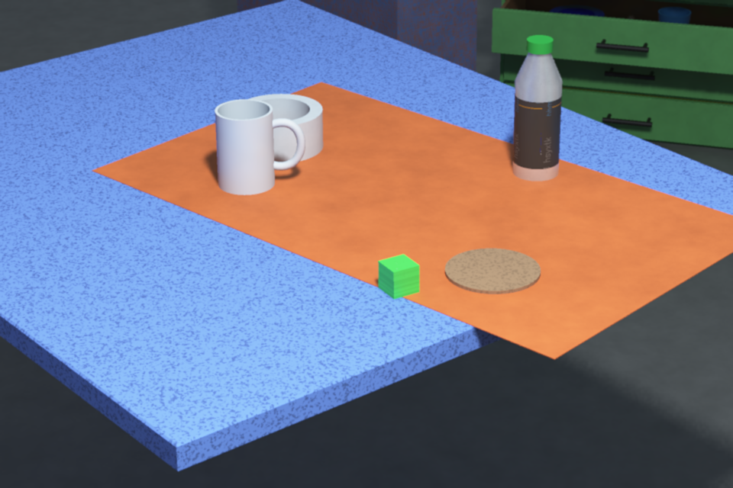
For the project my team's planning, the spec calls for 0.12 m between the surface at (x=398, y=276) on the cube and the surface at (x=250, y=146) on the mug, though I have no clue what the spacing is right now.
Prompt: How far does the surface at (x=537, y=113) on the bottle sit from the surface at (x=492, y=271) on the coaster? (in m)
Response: 0.26

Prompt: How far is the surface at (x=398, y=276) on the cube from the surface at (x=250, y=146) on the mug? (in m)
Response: 0.31

